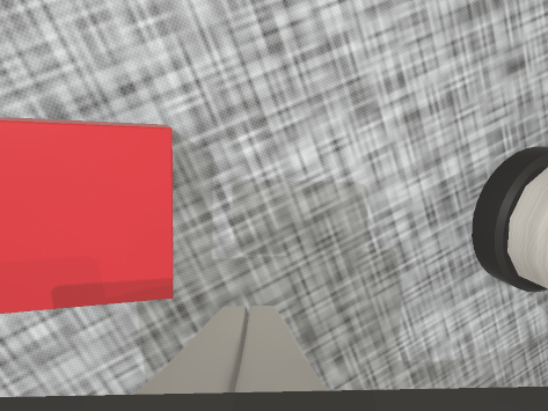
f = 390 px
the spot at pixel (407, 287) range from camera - 9.1 in
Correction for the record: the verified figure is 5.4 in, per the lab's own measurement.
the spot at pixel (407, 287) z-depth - 5.4 in
